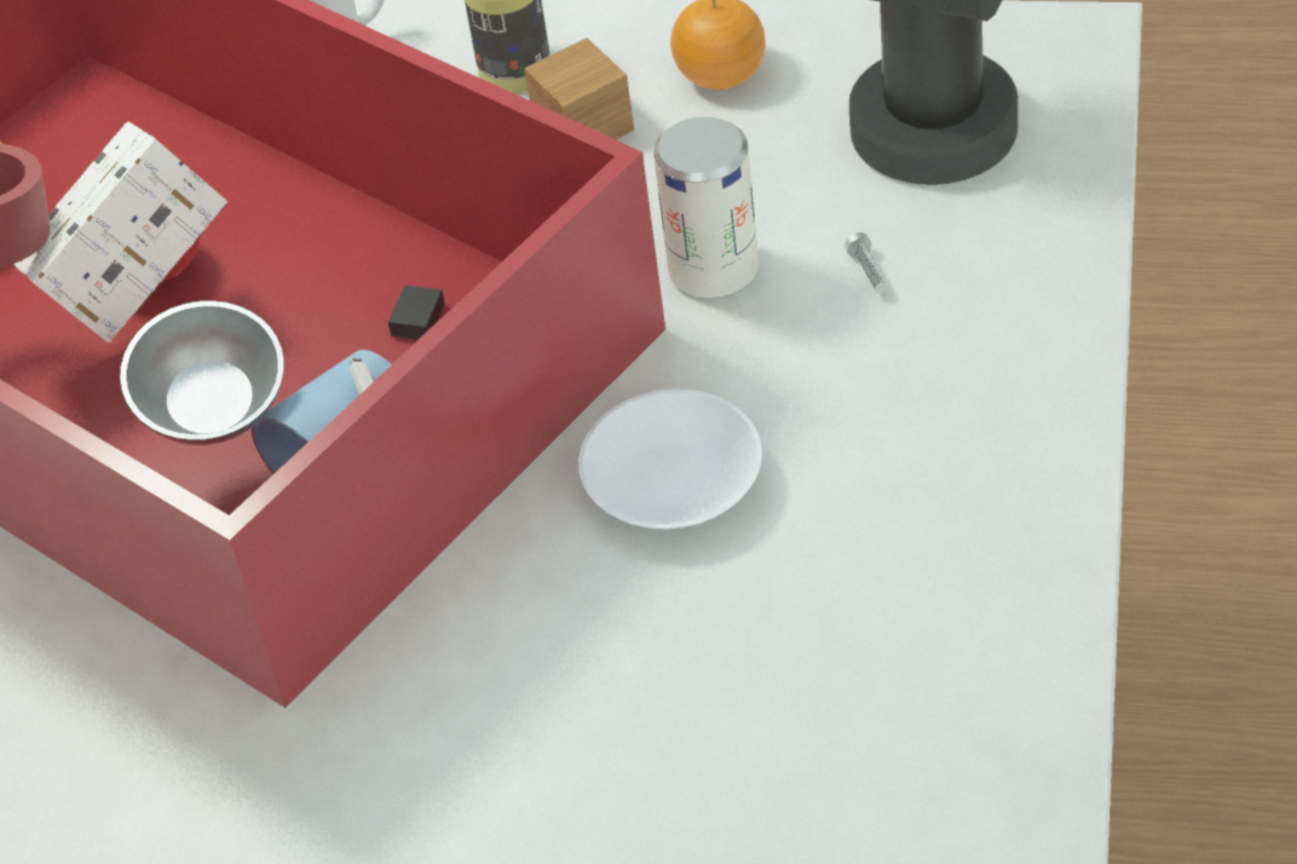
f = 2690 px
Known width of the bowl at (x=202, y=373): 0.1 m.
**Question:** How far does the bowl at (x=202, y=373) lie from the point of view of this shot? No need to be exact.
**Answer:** 1.7 m

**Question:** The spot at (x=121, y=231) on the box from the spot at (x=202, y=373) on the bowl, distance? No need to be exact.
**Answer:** 0.1 m

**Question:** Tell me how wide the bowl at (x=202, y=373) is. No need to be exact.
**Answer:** 0.1 m

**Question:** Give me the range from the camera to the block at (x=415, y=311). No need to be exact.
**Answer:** 1.8 m

